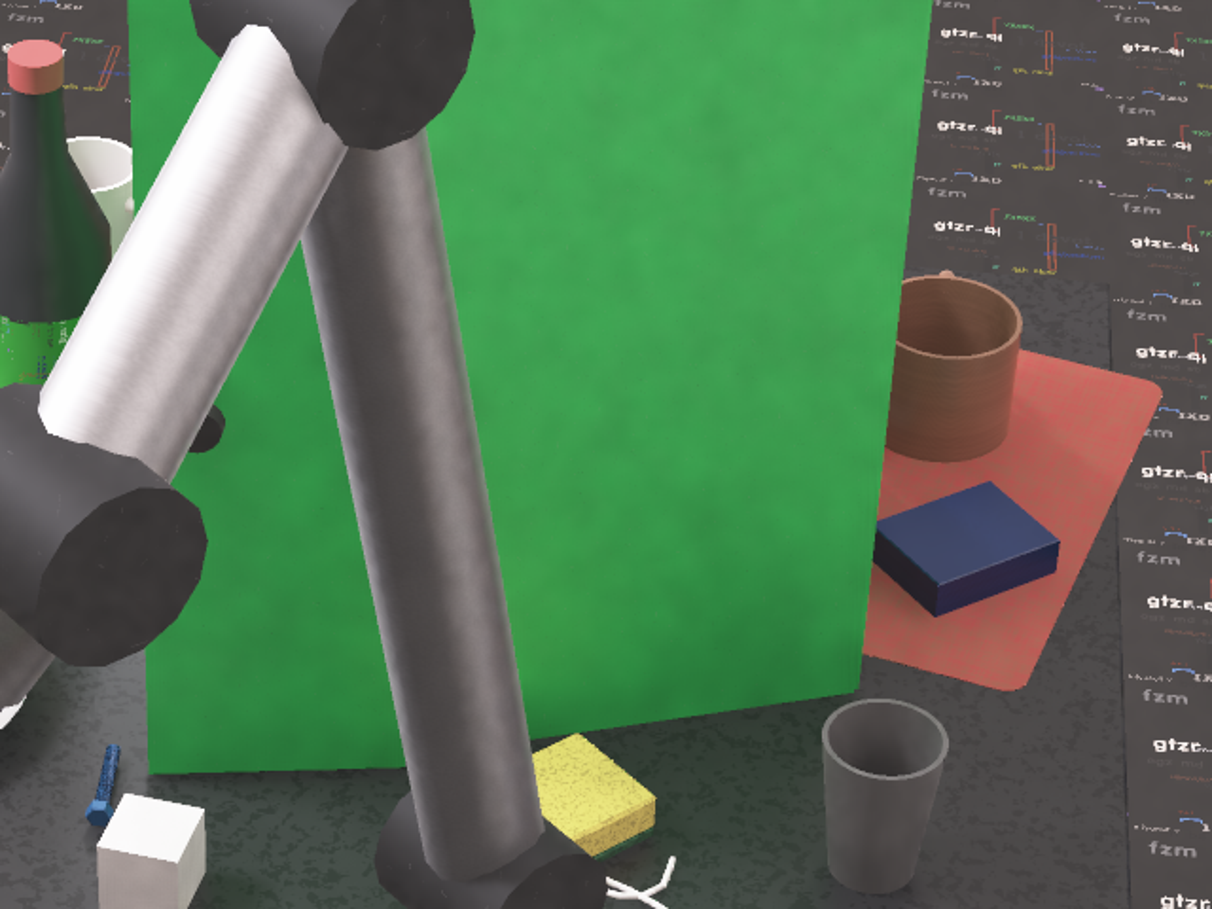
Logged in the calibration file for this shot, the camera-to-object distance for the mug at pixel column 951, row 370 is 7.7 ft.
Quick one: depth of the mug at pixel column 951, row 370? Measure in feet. 7.7
